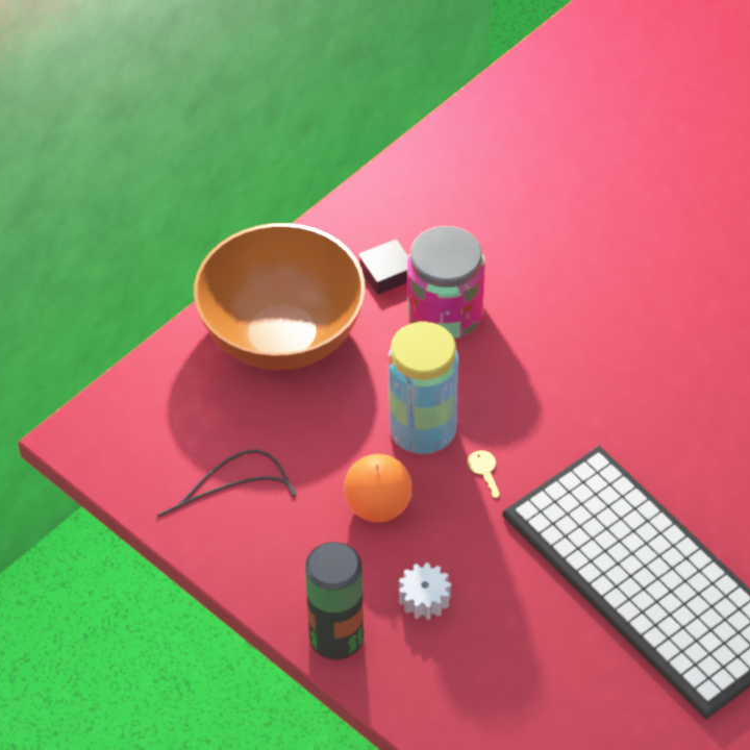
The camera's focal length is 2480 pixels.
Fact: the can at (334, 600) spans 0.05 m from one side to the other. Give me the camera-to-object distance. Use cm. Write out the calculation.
Actual size ≈ 5.0 cm (your figure)
Endpoints: (307, 601), (362, 599)
Apparent size = √((362 − 307)² + (601 − 599)²) = 55 px
Depth = focal length × actual size / apparent size = 2480 × 5.0 / 55 = 225.5 cm
